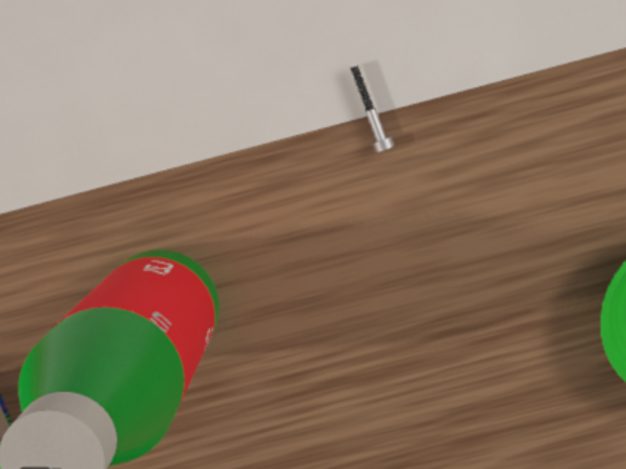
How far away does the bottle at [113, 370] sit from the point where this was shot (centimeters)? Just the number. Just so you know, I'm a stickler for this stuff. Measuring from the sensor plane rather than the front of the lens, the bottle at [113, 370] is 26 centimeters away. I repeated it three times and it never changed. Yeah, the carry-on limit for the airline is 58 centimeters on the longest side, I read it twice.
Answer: 26
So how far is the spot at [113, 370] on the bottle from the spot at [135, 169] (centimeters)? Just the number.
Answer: 13.2
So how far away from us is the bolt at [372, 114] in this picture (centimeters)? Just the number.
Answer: 35.1
